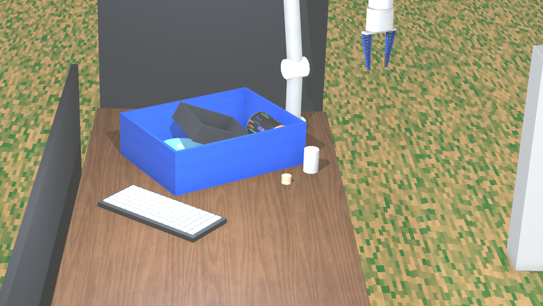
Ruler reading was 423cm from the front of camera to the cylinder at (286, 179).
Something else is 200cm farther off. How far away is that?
That comes to 623cm.
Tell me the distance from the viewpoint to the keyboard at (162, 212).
Depth: 396cm.
